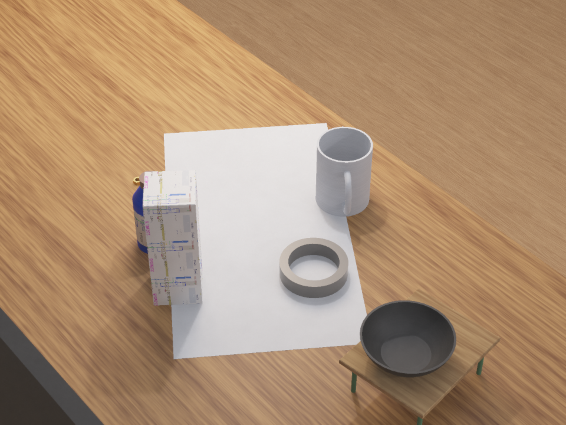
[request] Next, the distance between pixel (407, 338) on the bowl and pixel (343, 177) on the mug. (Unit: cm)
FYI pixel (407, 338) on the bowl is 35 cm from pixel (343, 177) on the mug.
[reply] It comes to 35 cm.
